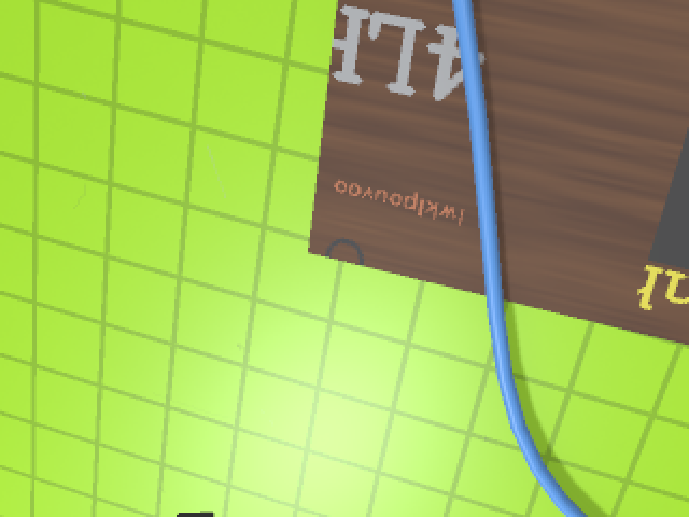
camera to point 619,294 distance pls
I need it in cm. roughly 17.6 centimetres
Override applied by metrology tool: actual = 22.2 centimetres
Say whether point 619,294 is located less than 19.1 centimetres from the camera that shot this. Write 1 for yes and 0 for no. 0
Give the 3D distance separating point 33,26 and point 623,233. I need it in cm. roughly 16.3 centimetres
